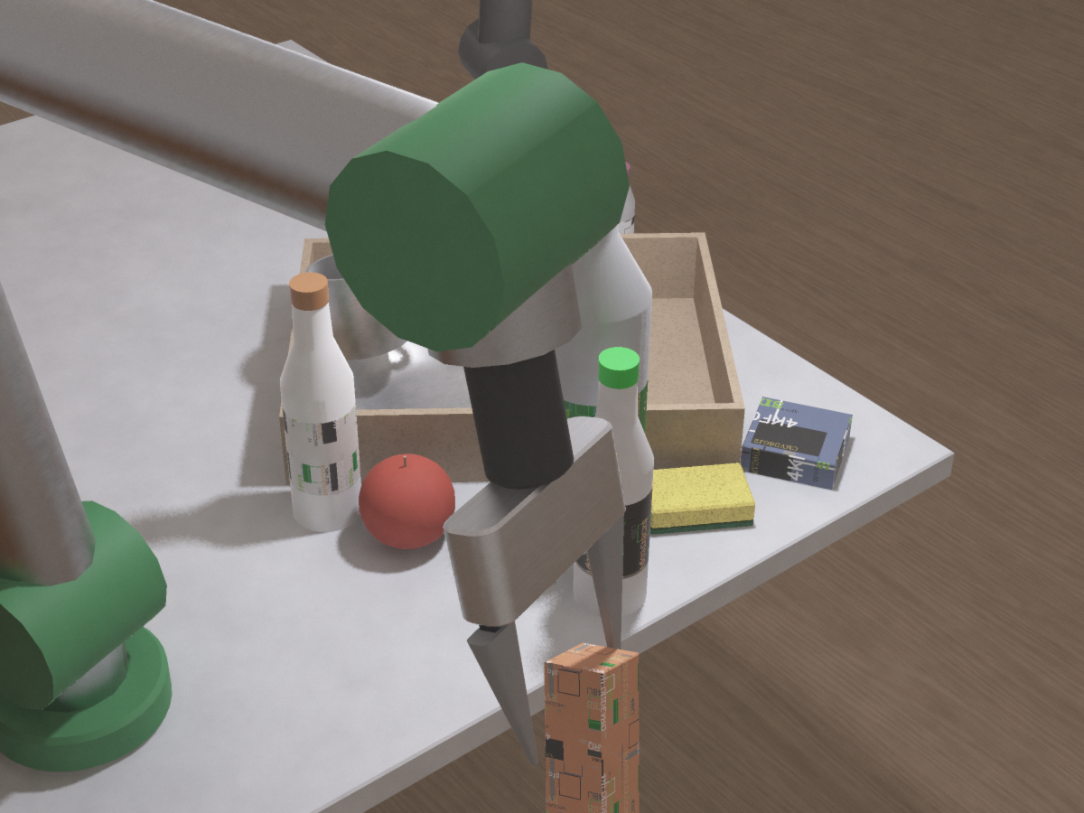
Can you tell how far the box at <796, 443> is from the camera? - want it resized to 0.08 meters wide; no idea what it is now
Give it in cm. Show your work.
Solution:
Physical size ≈ 8.6 cm
Edges: (748, 432), (844, 452)
Size in pixels = sqrt((844 - 748)^2 + (452 - 432)^2) = 98 px
Focal length ≈ 1730 px
Depth = focal length * physical size / size in pixels = 1730 * 8.6 / 98 = 151.8 cm
